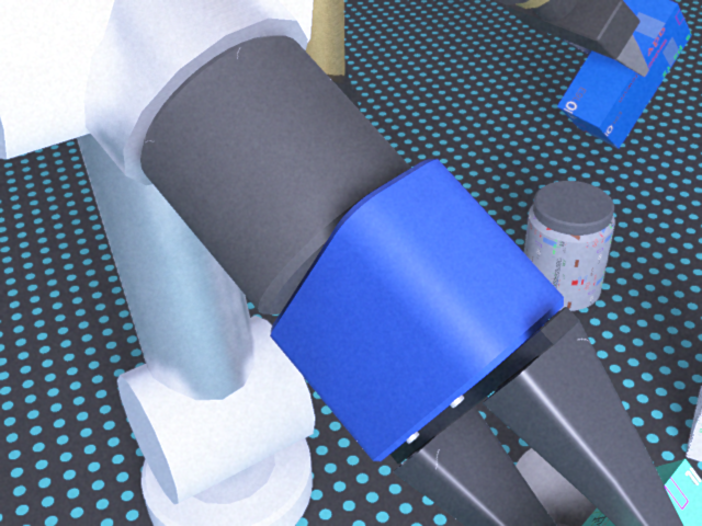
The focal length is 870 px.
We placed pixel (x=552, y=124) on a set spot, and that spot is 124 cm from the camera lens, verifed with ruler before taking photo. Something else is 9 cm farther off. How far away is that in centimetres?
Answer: 133 cm.
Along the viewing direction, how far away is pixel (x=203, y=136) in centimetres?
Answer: 28.1 cm.
